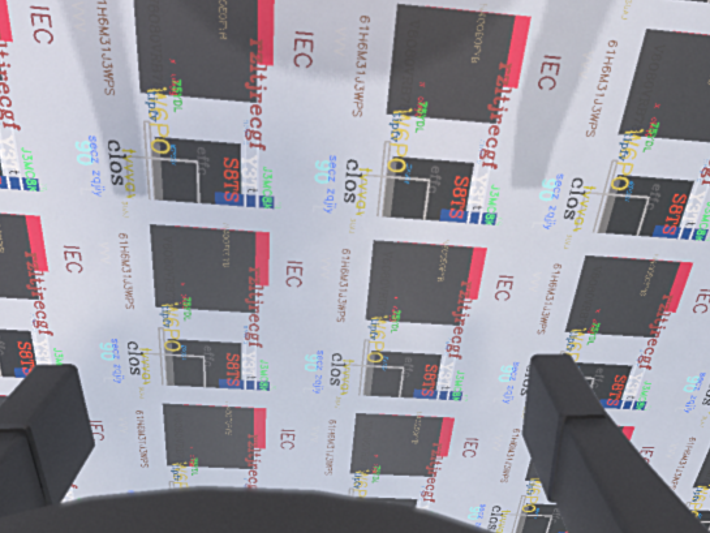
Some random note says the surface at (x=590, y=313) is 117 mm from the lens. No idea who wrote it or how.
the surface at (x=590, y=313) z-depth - 154 mm
